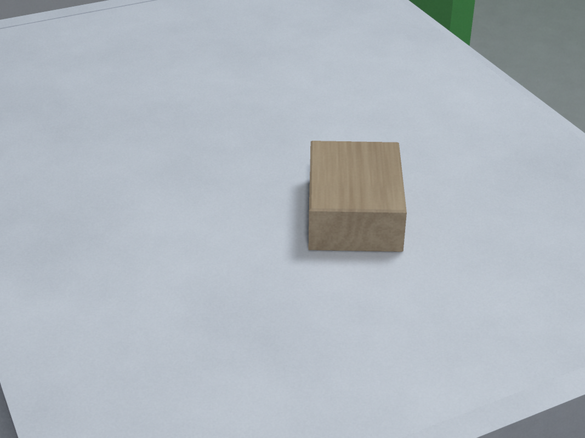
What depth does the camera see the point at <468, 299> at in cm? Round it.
Maybe 33cm.
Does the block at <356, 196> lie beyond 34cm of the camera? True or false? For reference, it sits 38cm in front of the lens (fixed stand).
true
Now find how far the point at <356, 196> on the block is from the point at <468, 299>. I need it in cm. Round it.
It comes to 6cm.
